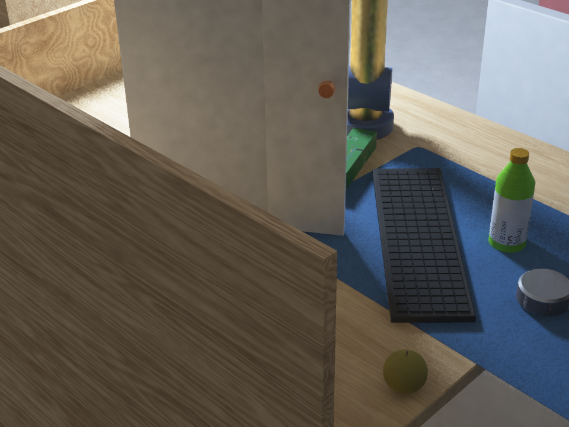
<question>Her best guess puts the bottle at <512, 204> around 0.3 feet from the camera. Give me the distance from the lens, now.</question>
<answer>5.2 feet</answer>
